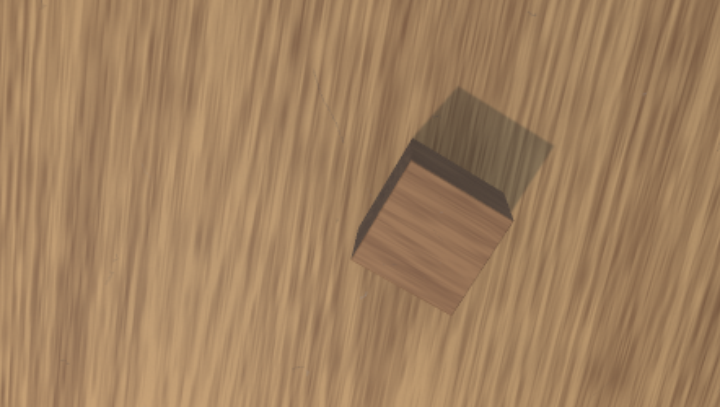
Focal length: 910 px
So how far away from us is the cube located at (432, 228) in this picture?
23.5 centimetres
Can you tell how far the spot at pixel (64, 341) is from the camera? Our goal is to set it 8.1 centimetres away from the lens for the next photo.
28.4 centimetres
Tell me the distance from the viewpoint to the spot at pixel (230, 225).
27.1 centimetres
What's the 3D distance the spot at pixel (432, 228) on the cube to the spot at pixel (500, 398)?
7.5 centimetres
